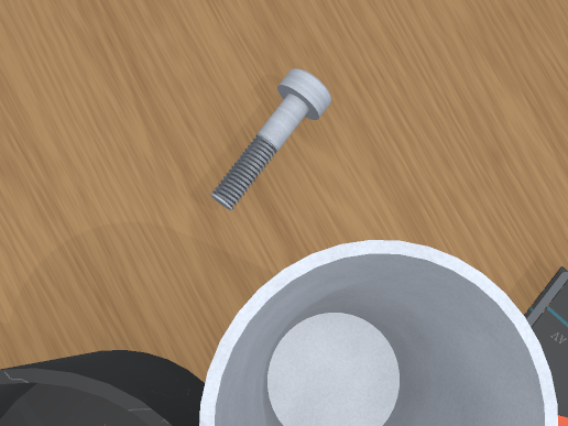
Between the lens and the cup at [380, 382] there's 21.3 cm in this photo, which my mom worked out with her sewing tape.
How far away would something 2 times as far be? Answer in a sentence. That comes to 42.6 cm.
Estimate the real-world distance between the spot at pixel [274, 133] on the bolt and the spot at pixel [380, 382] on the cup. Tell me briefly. 9.7 cm
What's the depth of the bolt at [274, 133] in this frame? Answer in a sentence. The depth is 21.7 cm.
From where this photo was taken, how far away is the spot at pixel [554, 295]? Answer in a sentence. The depth is 21.5 cm.
